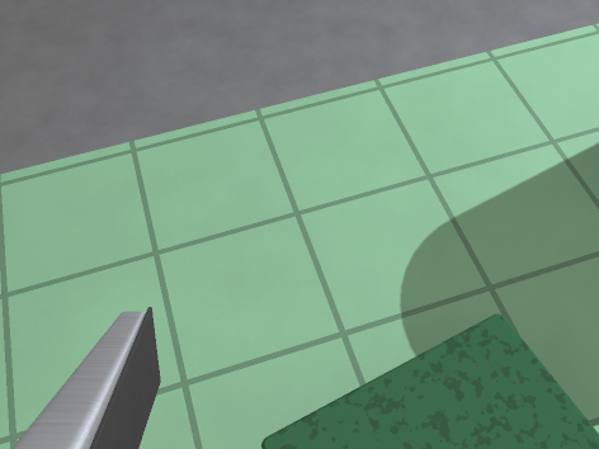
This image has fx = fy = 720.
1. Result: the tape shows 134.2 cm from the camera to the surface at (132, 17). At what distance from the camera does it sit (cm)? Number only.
134.2
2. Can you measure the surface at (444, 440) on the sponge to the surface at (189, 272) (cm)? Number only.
12.1
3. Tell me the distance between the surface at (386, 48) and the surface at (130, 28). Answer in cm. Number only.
46.9
